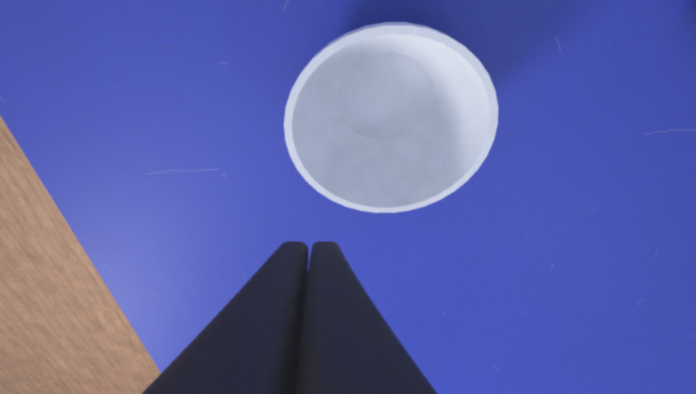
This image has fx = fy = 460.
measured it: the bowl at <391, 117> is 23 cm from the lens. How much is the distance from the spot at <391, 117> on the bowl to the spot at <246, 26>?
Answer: 7.9 cm
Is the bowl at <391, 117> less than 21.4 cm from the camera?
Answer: No
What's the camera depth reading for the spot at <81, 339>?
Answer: 206.3 cm
